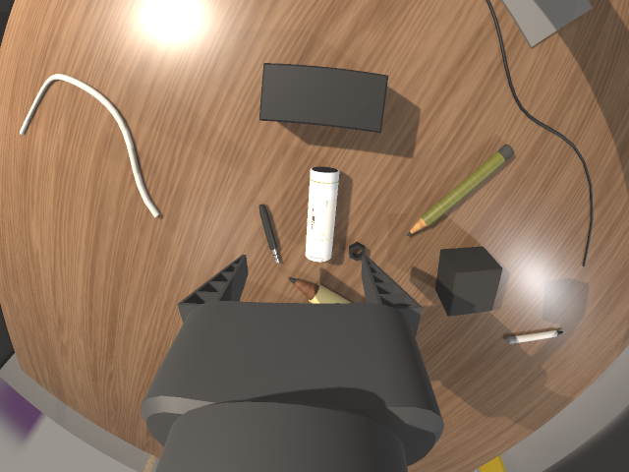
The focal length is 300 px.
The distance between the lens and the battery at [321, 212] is 22 centimetres.
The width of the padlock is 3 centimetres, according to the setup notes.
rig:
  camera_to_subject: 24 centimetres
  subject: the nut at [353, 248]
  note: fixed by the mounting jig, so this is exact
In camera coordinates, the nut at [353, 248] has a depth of 24 centimetres.
